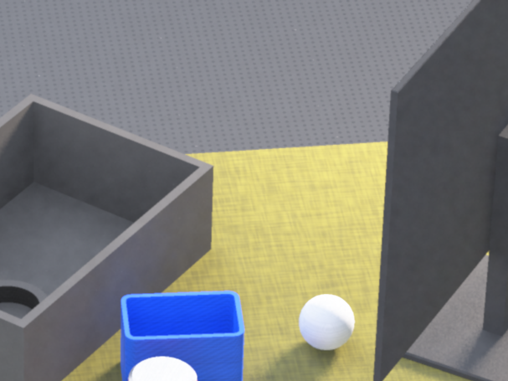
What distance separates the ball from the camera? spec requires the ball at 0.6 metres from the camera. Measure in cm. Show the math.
True size ≈ 6.2 cm
Edges: (299, 322), (353, 322)
Apparent size = 353 − 299 = 54 px
Focal length ≈ 3840 px
Depth = focal length × true size ÷ apparent size = 3840 × 6.2 ÷ 54 = 440.9 cm
